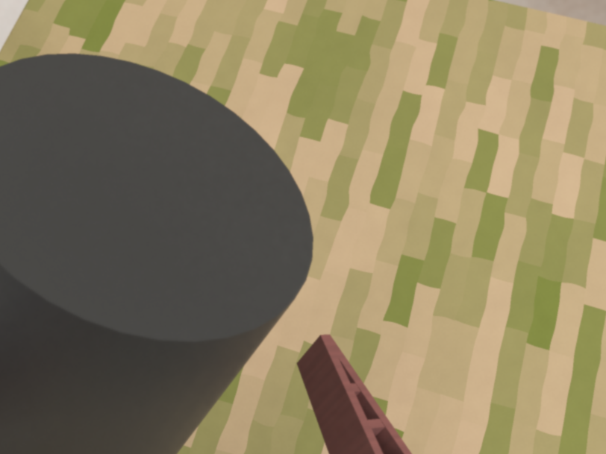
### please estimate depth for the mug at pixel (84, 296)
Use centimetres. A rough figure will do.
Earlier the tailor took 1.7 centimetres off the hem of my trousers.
Around 14 centimetres

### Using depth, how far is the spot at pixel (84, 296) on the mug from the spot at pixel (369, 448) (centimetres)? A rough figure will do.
Around 10 centimetres

